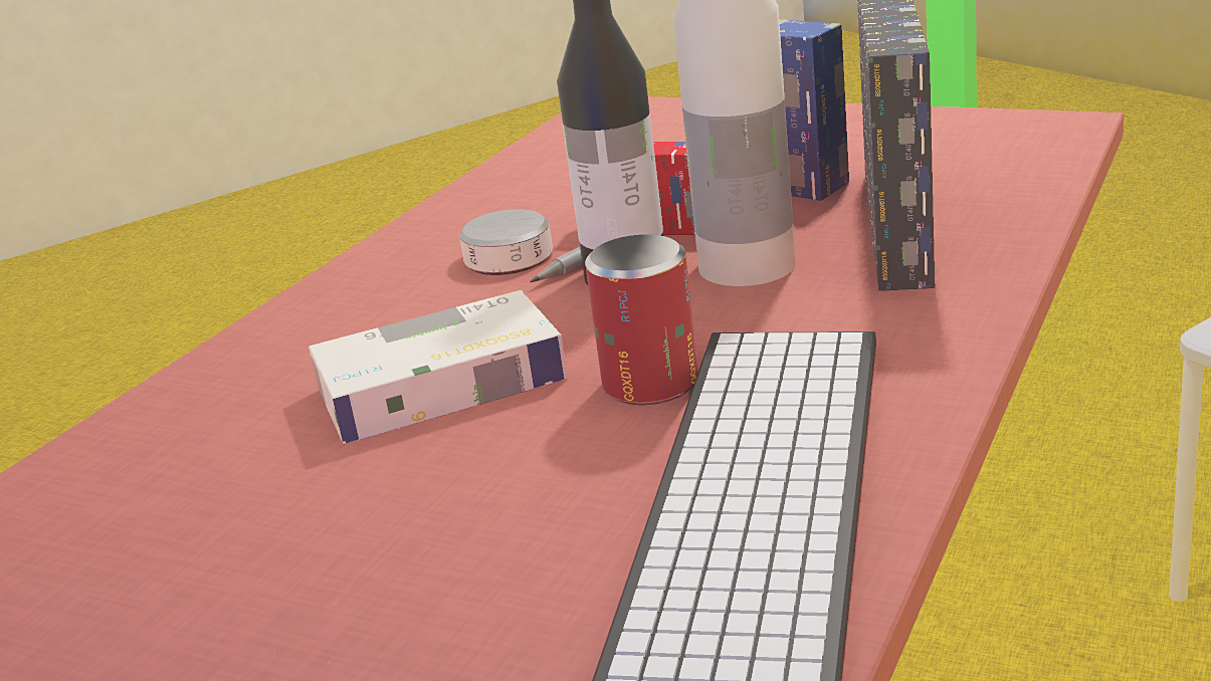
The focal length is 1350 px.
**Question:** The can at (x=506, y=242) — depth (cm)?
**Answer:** It's 123.9 cm away.

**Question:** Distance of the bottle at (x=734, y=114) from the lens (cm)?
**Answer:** It's about 111.6 cm away.

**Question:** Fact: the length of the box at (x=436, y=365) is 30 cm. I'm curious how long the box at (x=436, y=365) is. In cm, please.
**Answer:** 30 cm, as you mentioned.

